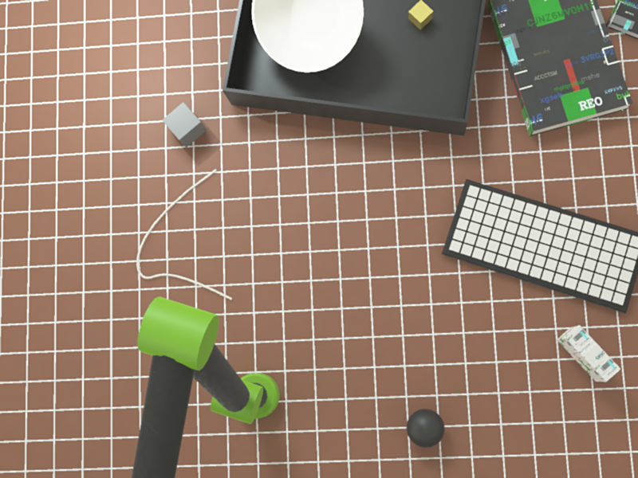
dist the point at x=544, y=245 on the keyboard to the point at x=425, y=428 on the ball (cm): 34.7
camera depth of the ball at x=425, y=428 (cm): 125.6
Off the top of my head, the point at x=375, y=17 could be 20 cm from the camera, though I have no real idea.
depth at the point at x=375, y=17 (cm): 142.6
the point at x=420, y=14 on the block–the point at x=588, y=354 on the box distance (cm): 61.4
